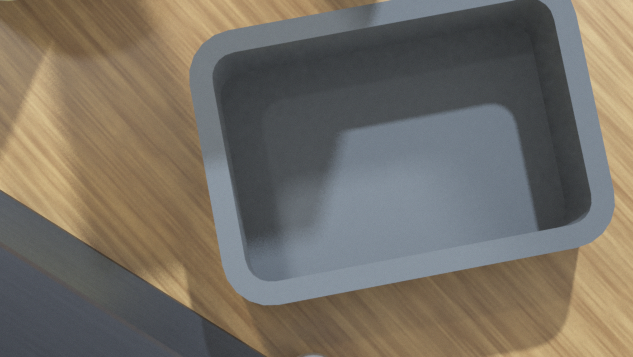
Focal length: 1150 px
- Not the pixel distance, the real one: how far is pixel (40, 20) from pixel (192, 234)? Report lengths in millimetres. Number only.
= 89
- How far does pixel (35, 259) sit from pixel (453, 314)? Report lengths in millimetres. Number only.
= 137
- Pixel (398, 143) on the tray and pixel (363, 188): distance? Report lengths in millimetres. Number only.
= 19
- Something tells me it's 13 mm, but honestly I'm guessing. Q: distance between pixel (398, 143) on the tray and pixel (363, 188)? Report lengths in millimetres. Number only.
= 19
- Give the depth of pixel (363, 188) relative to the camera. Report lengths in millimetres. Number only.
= 381
